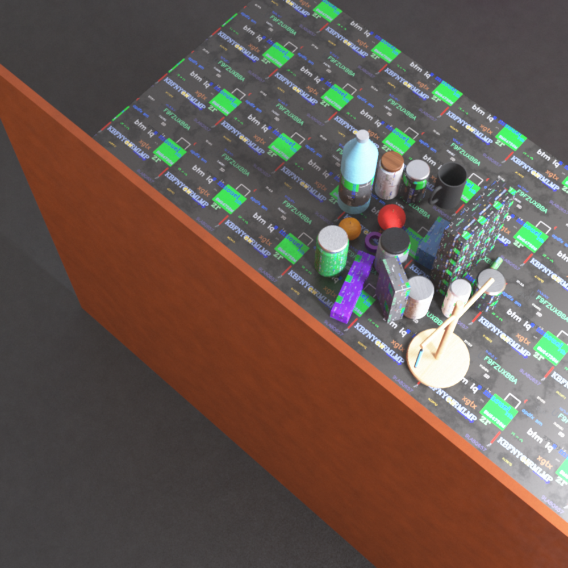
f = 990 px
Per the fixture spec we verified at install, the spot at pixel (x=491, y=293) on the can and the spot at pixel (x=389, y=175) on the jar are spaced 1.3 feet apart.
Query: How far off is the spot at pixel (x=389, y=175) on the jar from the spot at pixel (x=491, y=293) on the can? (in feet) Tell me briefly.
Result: 1.3 feet
